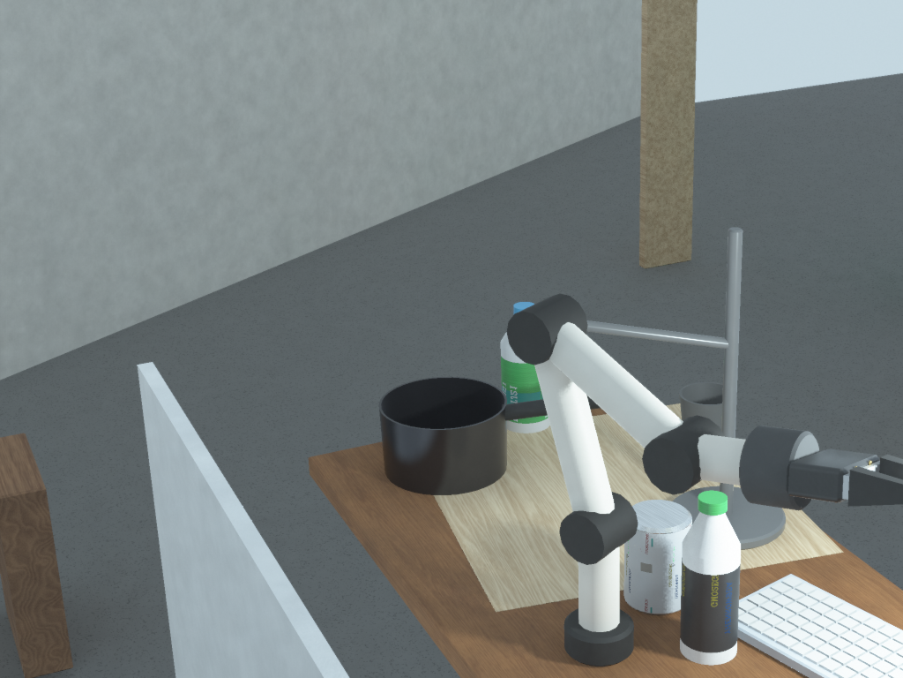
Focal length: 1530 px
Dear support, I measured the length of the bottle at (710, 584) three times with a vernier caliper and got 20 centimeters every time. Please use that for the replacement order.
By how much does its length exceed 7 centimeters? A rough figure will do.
13 centimeters.

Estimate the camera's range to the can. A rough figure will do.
176 centimeters.

